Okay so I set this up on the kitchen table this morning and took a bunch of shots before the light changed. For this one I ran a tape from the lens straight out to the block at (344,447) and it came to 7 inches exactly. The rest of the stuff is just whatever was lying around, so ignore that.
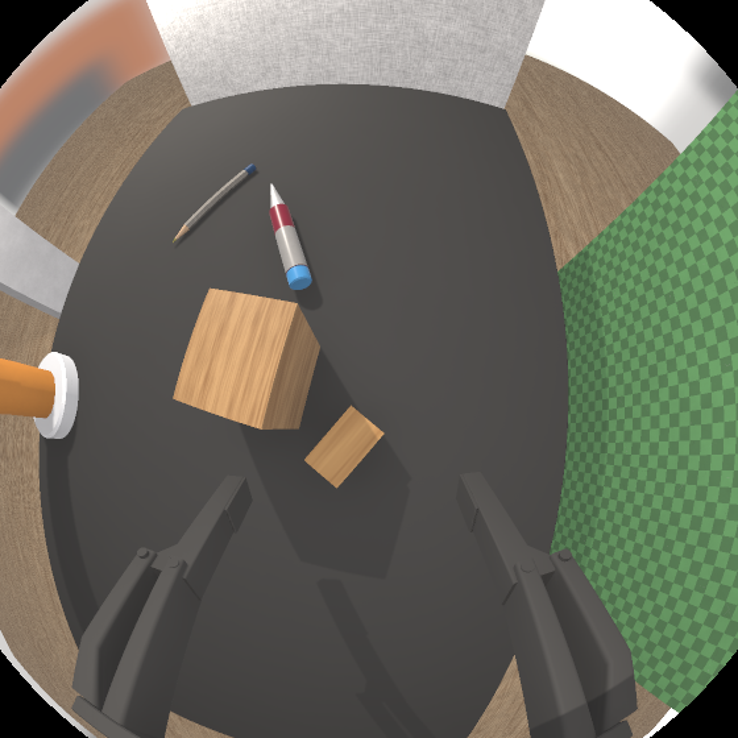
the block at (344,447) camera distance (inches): 7
